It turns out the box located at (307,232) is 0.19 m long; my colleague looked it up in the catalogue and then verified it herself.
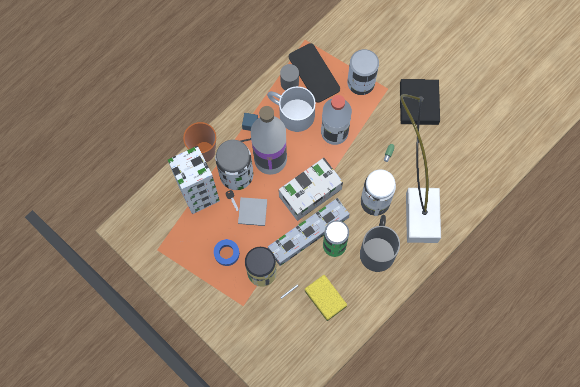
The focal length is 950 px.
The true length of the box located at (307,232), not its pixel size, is 0.19 m.
